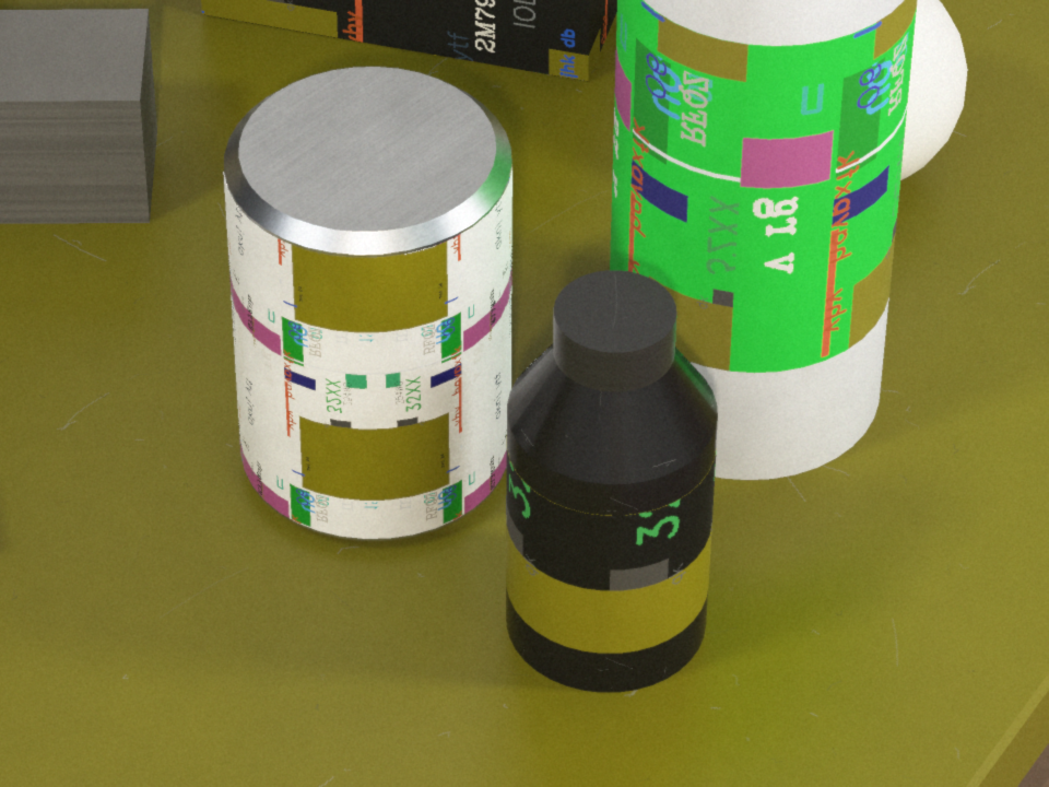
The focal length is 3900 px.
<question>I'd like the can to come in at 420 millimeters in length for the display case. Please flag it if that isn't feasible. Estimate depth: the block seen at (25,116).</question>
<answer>1119 millimeters</answer>
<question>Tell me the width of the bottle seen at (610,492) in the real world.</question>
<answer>52 millimeters</answer>
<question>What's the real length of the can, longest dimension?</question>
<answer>126 millimeters</answer>
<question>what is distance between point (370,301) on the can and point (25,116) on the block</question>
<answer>177 millimeters</answer>
